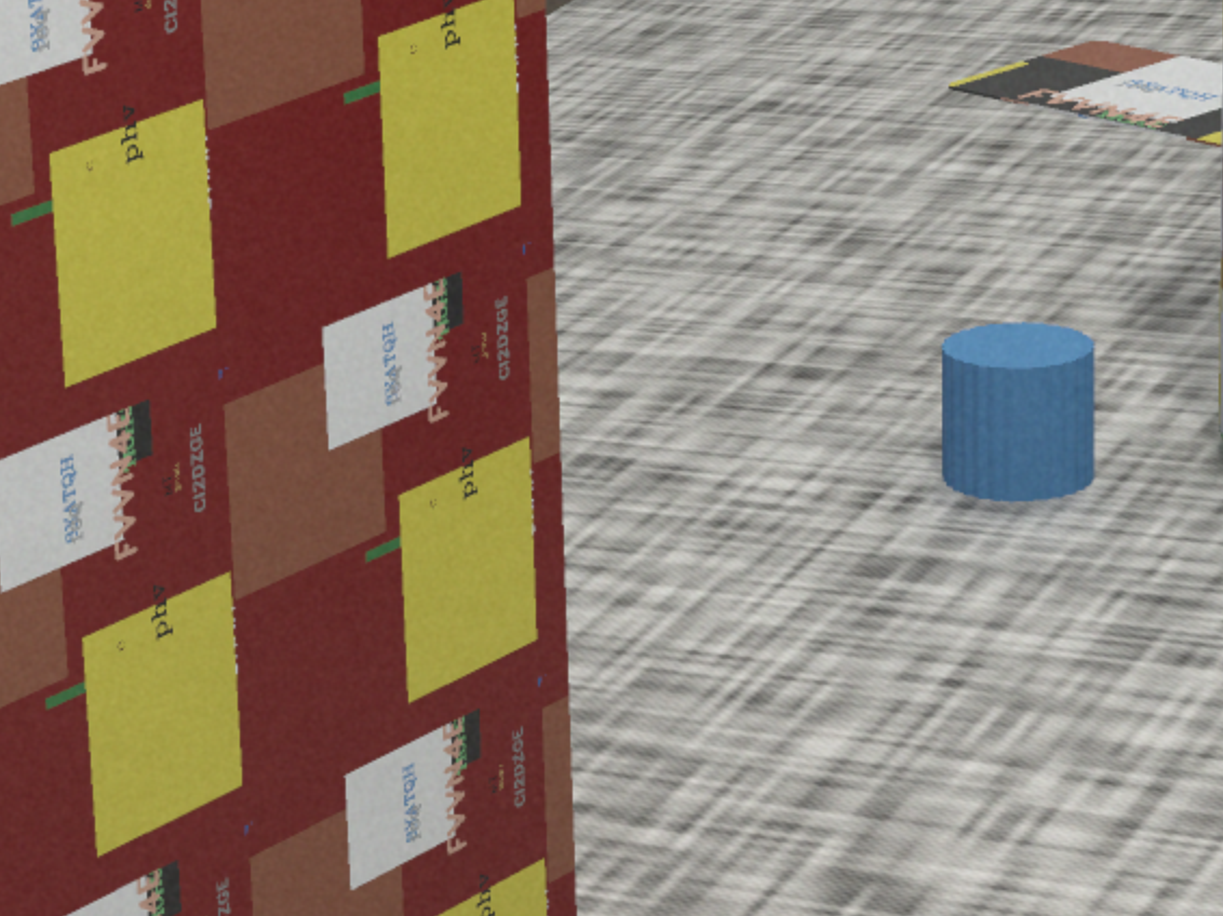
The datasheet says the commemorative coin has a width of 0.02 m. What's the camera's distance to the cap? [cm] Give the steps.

Physical size ≈ 2.7 cm
Edges: (943, 411), (1094, 411)
Size in pixels = 1094 - 943 = 151 px
Focal length ≈ 5080 px
Depth = focal length · physical size / size in pixels = 5080 · 2.7 / 151 = 90.8 cm
